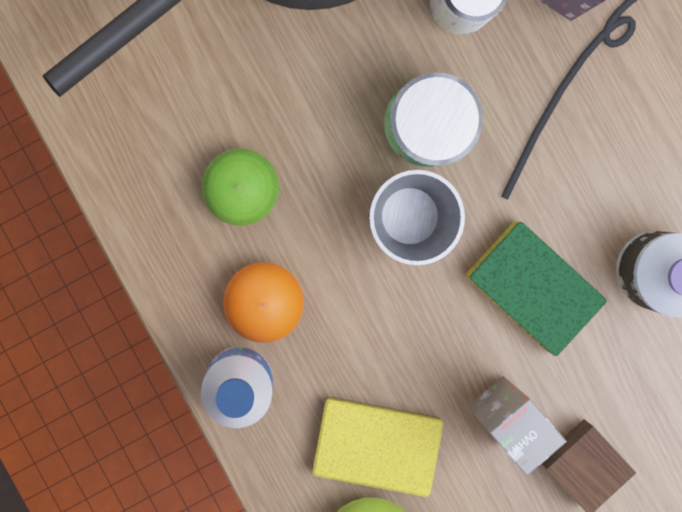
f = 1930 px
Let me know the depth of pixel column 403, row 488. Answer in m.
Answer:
1.63 metres.
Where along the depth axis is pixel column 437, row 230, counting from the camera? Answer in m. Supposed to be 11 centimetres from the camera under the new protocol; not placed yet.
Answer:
1.63 metres.
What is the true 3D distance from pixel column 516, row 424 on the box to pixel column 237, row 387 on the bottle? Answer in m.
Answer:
0.22 metres.
